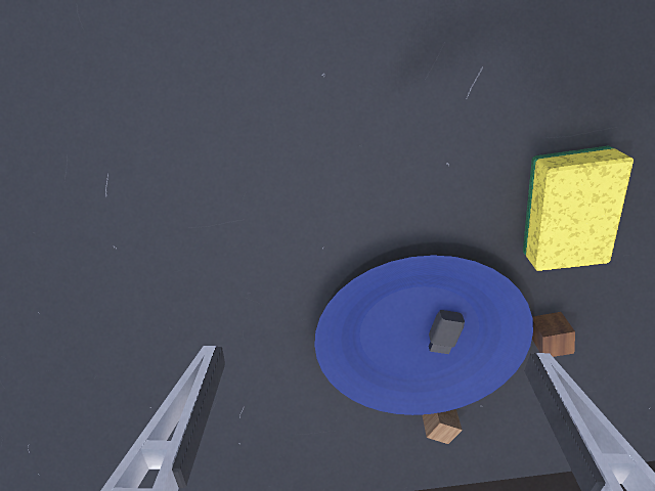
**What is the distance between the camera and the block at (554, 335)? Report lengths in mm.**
359 millimetres.

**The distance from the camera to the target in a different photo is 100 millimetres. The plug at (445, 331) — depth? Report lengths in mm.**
370 millimetres or so.

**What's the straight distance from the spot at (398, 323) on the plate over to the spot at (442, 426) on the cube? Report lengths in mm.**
About 132 millimetres.

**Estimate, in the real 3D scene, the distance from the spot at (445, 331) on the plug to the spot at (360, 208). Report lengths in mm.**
Estimated: 141 millimetres.

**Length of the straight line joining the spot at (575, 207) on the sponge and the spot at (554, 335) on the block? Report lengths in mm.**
My estimate is 127 millimetres.

